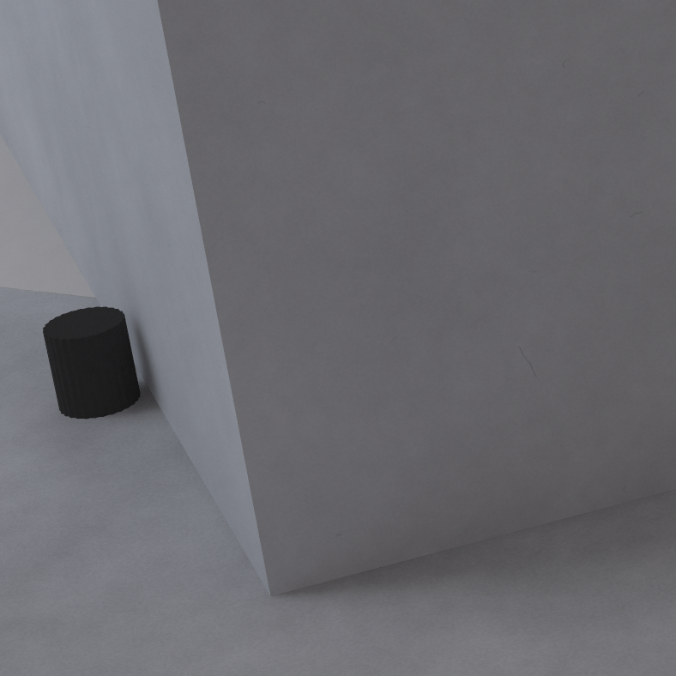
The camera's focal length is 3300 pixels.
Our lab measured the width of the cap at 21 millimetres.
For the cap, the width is 21 millimetres.
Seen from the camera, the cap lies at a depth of 841 millimetres.
